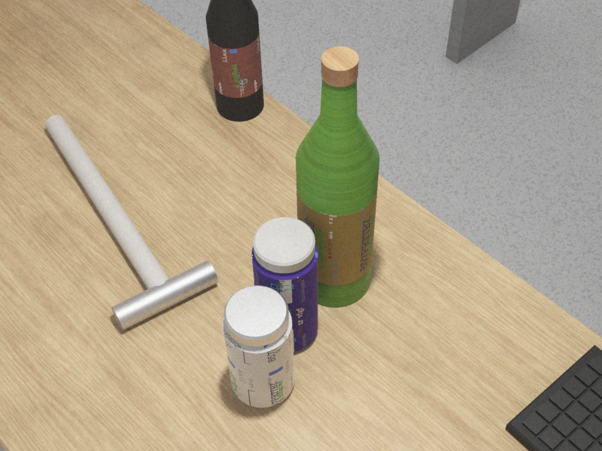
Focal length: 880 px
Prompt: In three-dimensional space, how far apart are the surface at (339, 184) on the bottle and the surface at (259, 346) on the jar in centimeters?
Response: about 15.6 centimetres

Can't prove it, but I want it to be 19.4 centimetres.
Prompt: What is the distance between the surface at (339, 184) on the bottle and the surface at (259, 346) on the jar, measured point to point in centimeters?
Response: about 15.6 centimetres

